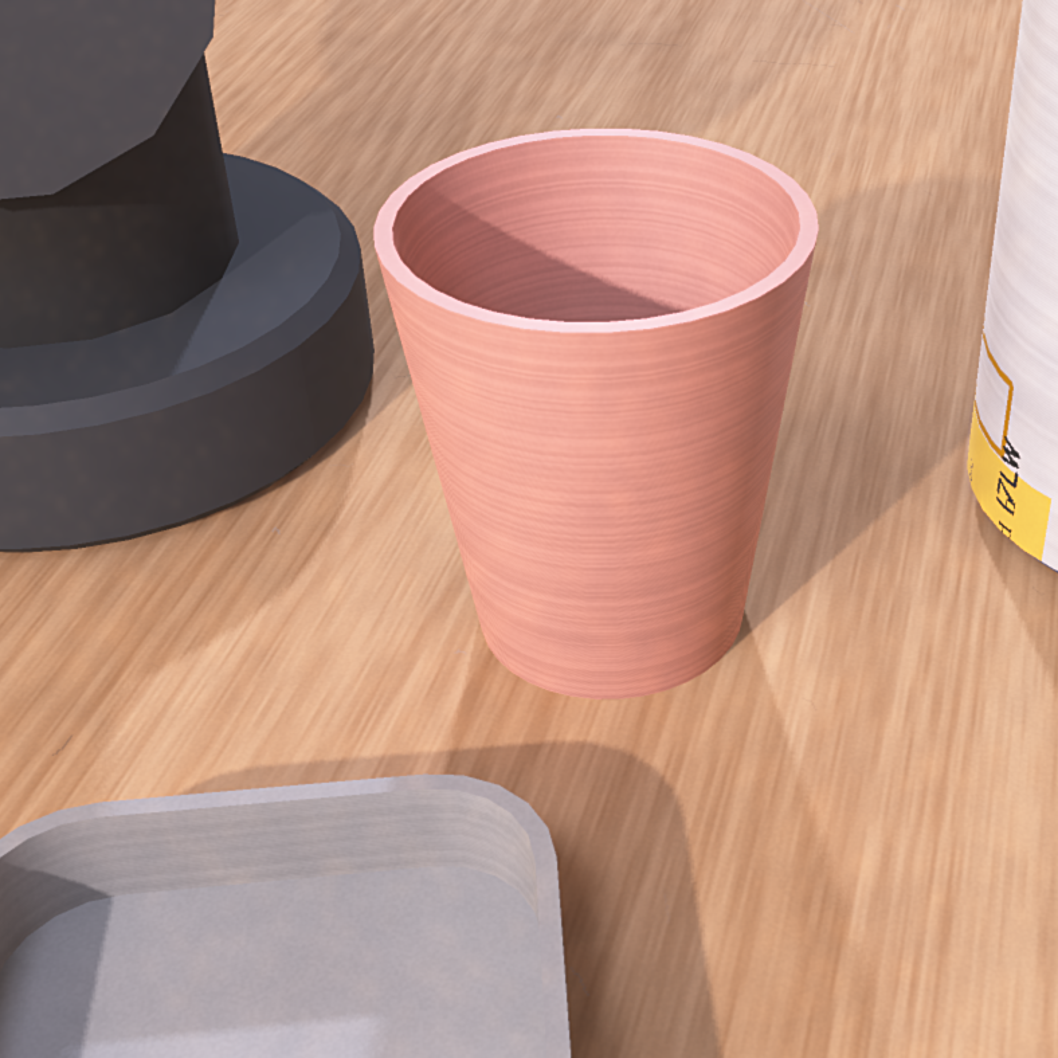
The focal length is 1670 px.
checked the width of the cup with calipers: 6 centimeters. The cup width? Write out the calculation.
True span = 6.0 cm, as given
Answer: 6.0 cm
